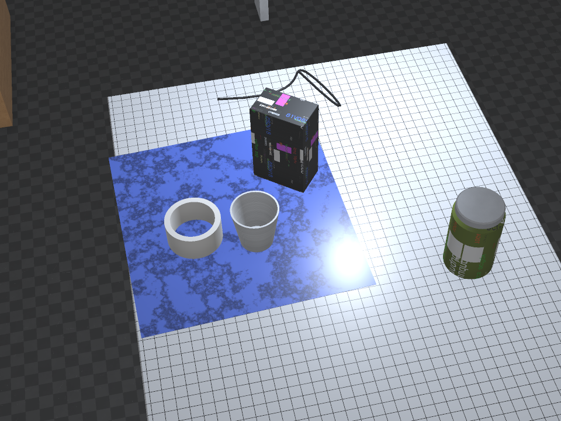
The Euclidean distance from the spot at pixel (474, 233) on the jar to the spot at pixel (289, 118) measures 36 centimetres.
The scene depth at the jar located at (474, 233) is 135 centimetres.
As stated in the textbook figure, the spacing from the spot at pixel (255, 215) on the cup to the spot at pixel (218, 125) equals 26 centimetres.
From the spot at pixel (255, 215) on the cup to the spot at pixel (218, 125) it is 26 centimetres.
